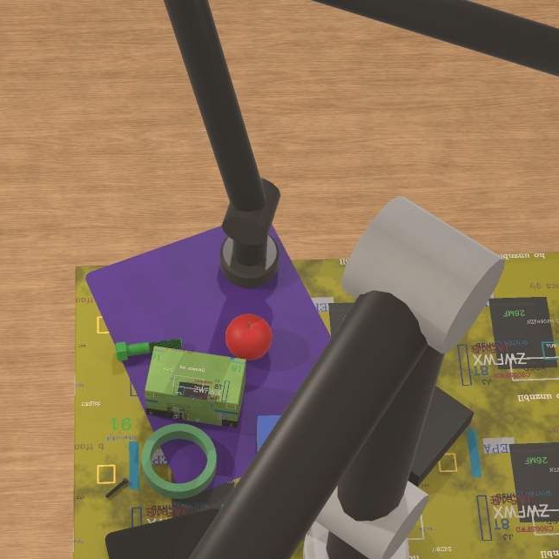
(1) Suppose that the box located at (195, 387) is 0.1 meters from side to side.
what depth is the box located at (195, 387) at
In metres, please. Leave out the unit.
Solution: 1.63
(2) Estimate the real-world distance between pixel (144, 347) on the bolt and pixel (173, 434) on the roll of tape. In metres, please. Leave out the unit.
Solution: 0.11
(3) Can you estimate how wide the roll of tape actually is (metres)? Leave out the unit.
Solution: 0.08
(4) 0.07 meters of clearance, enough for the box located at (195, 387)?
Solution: nope
